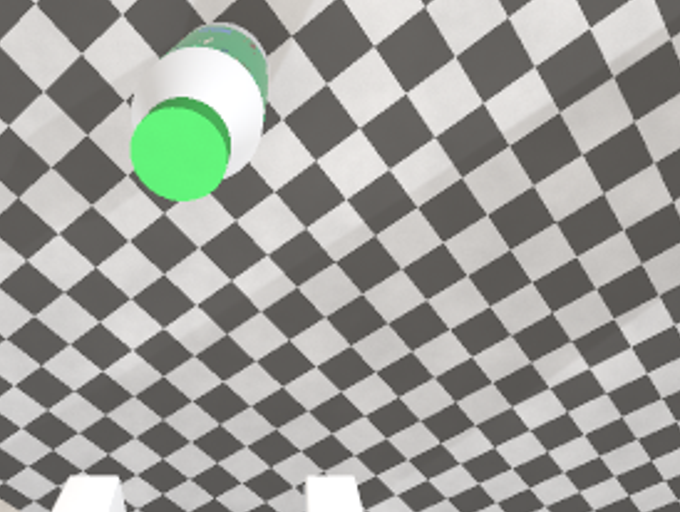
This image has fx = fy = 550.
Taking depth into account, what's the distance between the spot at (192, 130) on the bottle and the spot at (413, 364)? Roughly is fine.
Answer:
~26 cm
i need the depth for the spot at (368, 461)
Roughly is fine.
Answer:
~43 cm
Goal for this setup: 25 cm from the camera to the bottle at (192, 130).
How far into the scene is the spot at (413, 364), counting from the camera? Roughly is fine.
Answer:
~38 cm
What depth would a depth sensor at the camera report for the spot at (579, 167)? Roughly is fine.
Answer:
~32 cm
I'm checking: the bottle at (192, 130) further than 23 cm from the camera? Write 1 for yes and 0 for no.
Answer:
0
